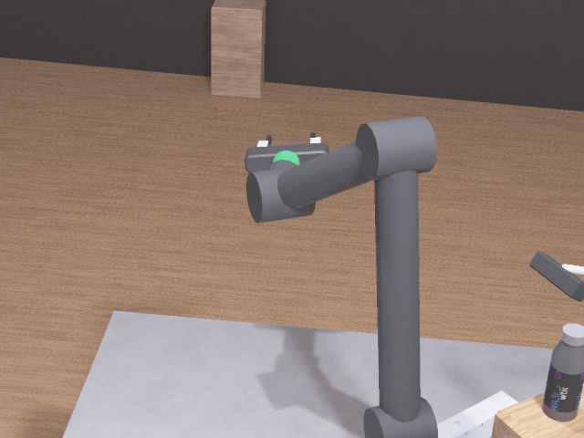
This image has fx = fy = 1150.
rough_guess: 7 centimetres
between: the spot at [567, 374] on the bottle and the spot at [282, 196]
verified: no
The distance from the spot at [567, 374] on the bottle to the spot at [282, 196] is 53 centimetres.
